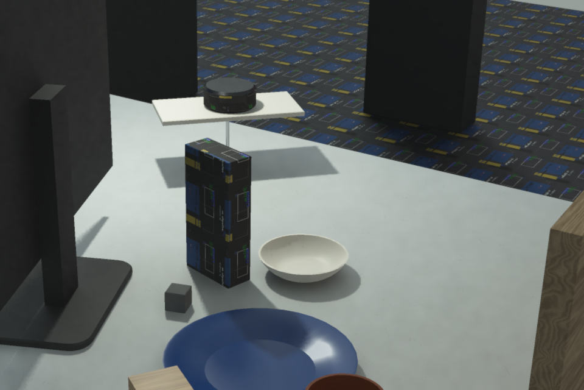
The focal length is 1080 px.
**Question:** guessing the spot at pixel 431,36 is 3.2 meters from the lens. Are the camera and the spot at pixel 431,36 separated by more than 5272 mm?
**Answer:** Nope.

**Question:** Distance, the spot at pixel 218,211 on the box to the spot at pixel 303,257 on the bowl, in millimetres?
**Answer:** 166 mm.

